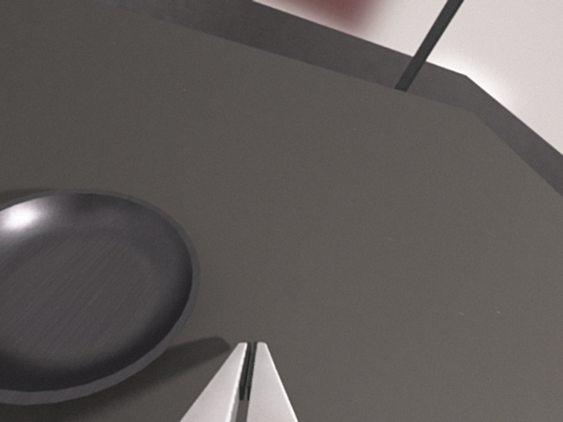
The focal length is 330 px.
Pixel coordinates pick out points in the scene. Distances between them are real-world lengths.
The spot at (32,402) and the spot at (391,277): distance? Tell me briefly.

Around 0.164 m.

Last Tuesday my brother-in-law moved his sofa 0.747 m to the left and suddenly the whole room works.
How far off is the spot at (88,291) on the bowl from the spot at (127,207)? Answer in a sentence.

They're about 0.038 m apart.

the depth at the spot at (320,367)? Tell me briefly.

Depth: 0.137 m.

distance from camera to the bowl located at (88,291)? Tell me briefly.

0.122 m.

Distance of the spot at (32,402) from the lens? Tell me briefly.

Estimated at 0.086 m.

